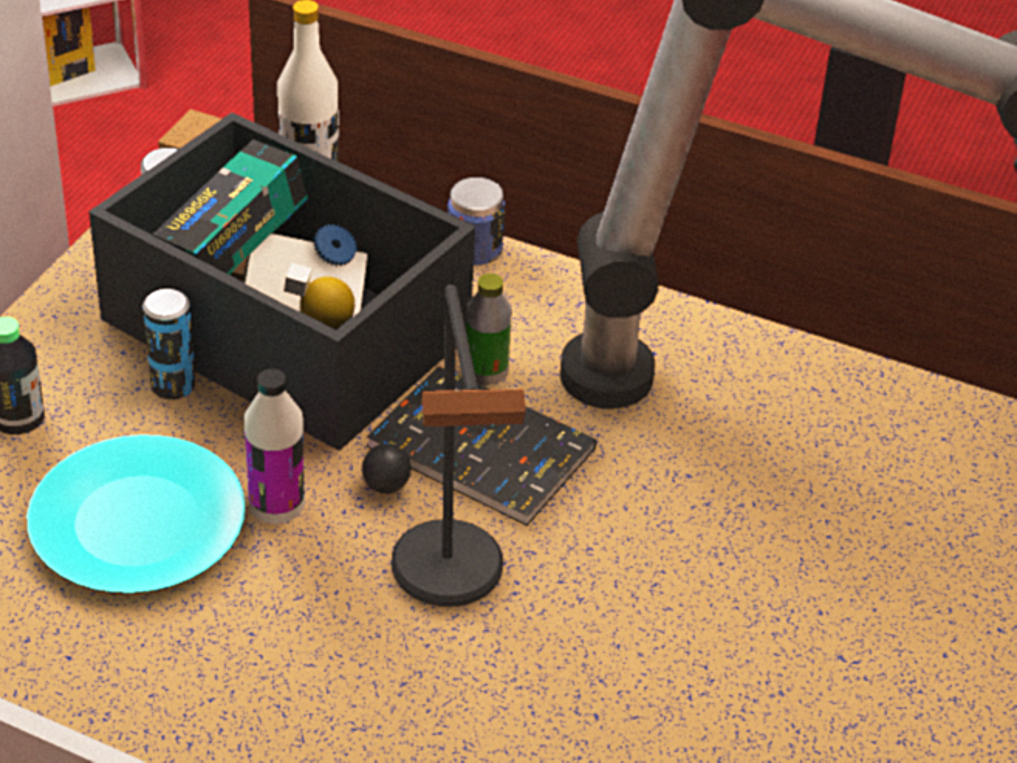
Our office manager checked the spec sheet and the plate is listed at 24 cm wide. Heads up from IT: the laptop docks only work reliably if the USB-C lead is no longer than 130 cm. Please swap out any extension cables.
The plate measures 24 cm across.
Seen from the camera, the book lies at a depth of 241 cm.
